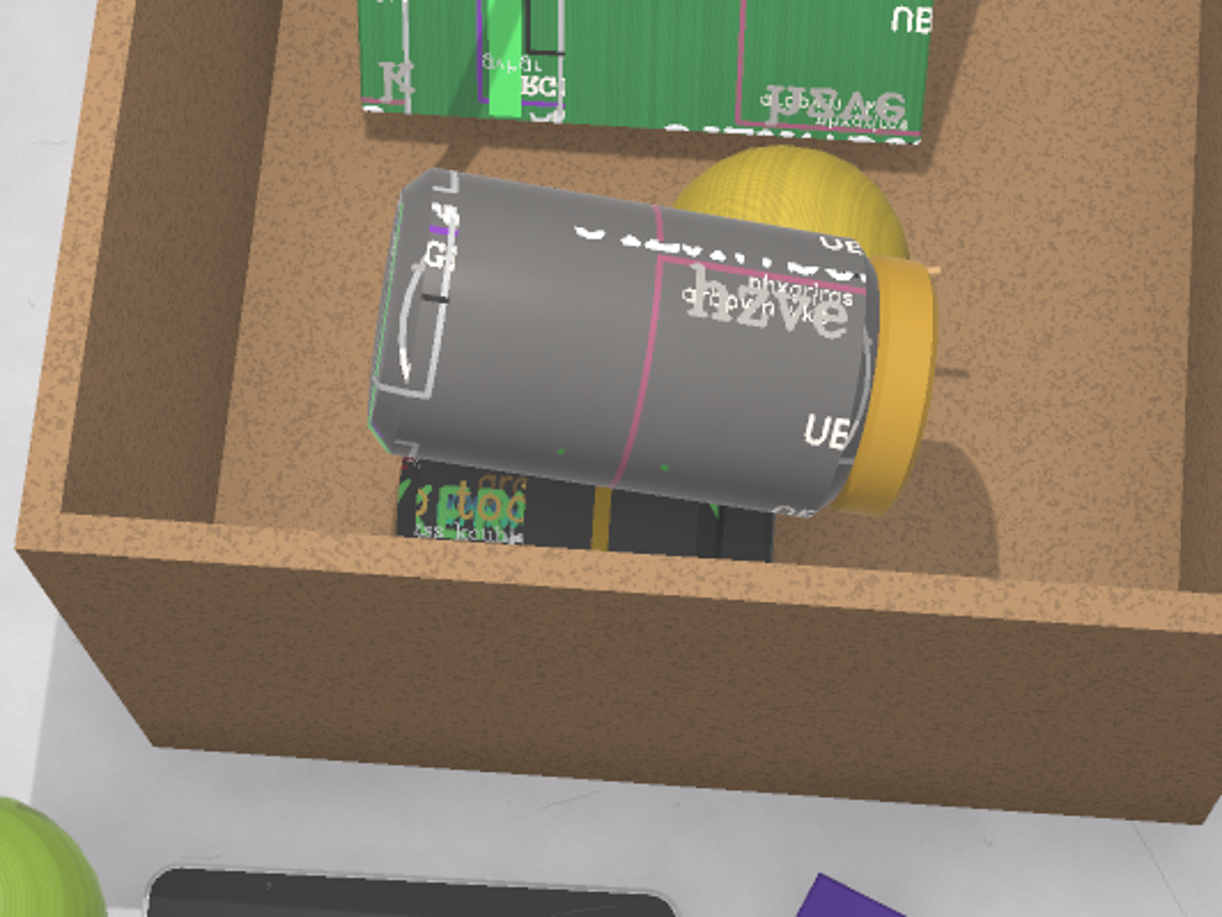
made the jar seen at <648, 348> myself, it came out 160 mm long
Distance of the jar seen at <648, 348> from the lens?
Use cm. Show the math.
Physical size = 16.0 cm (as stated)
Edge pixels: (379, 305), (931, 390)
Size in the image = √((931 − 379)² + (390 − 305)²) = 559 px
Focal length ≈ 2940 px
Distance from the camera = focal length × physical size ÷ size in the image = 2940 × 16.0 ÷ 559 = 84.2 cm
